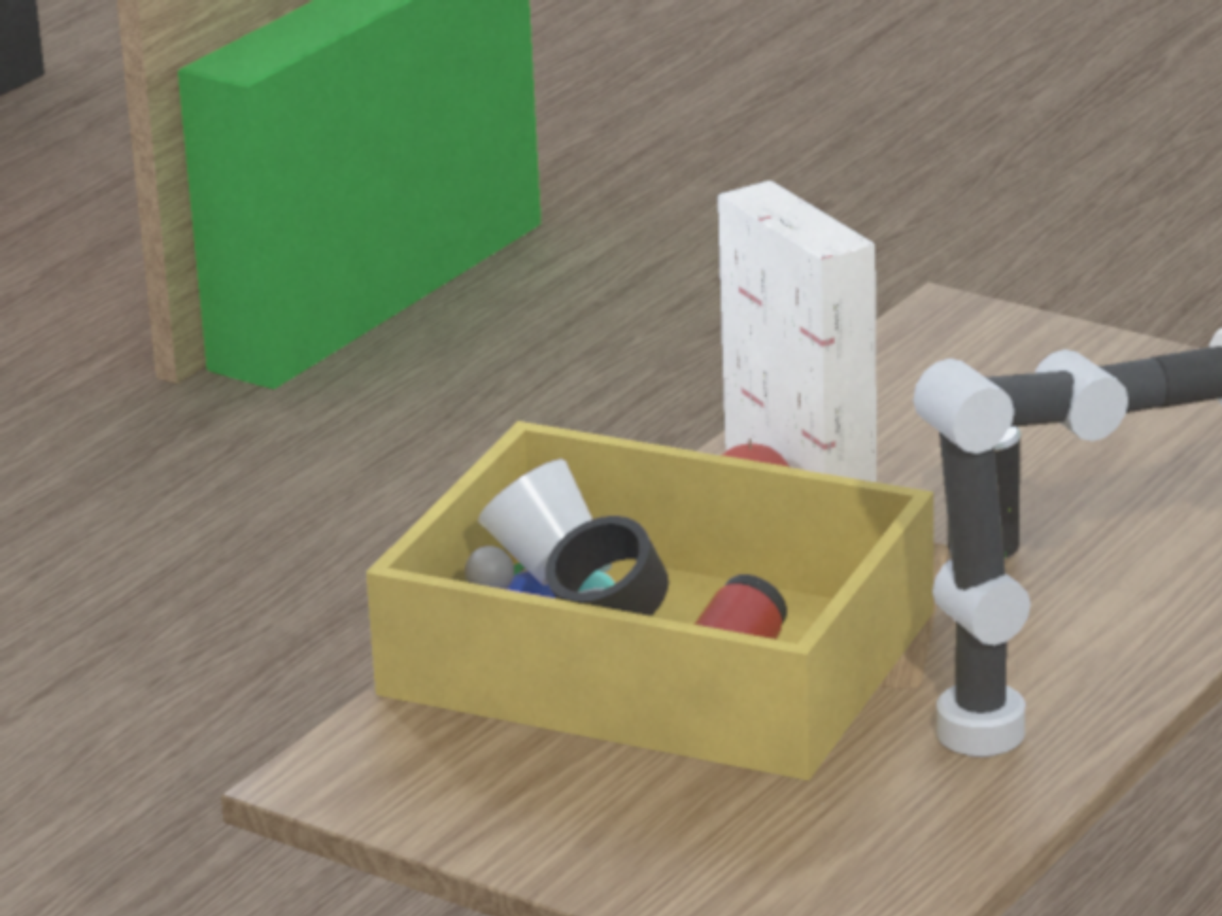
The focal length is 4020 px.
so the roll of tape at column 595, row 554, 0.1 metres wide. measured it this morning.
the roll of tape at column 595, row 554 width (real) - 0.1 metres
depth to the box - 3.6 metres
